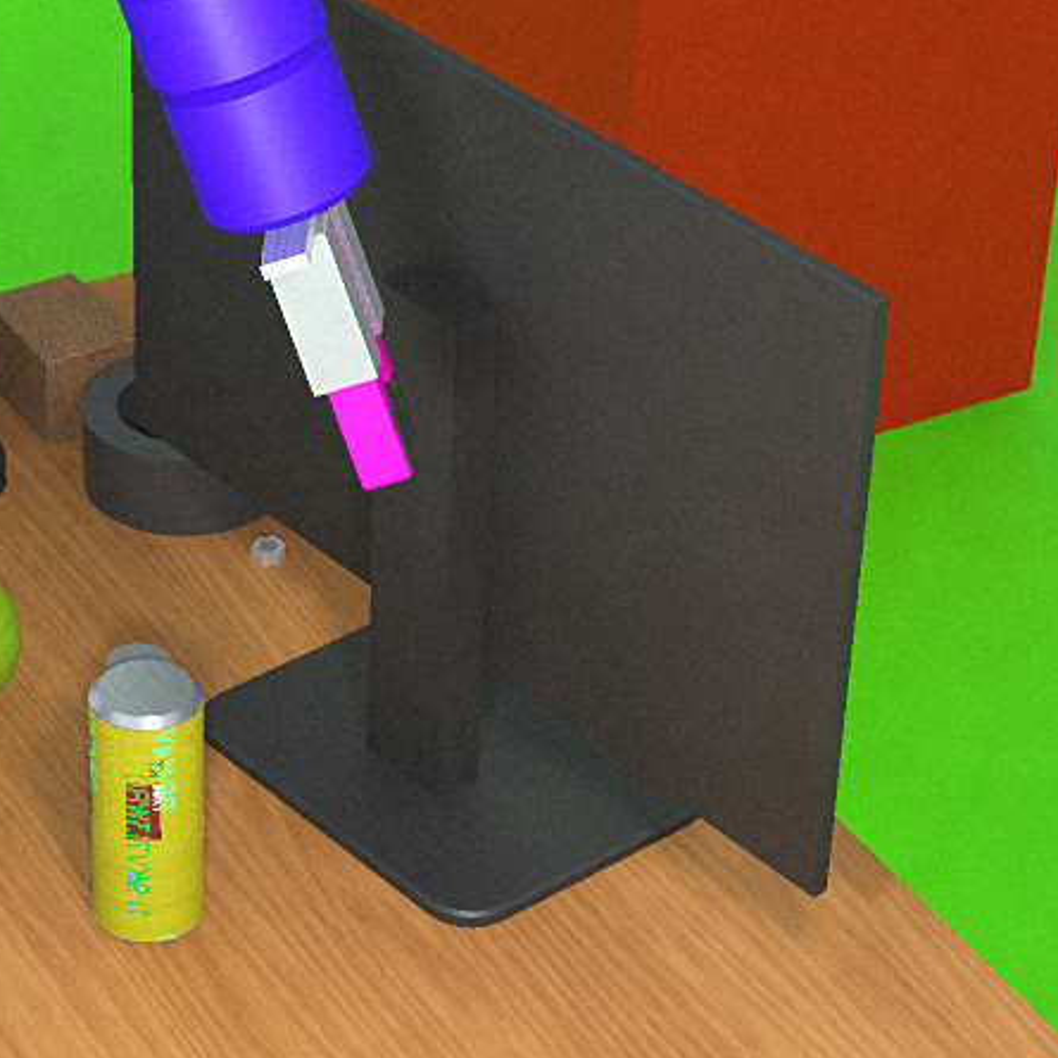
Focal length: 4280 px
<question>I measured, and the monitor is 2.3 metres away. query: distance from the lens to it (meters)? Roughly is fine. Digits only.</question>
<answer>2.3</answer>
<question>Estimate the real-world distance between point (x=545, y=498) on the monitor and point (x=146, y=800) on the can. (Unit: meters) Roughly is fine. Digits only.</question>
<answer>0.3</answer>
